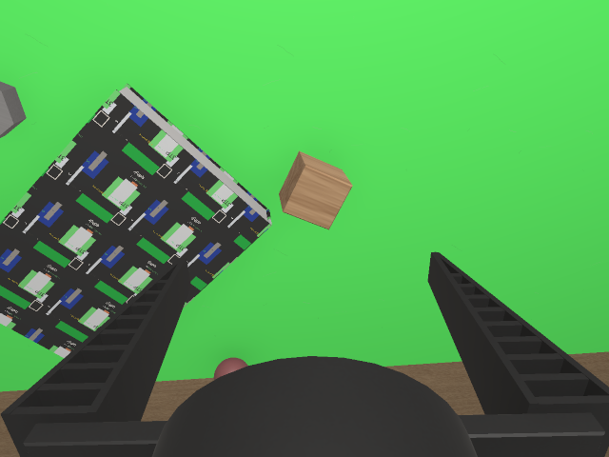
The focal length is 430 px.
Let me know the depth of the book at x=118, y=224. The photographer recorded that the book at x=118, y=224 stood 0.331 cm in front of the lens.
That 0.331 cm doesn't fit this picture. I'd estimate 0.331 metres.

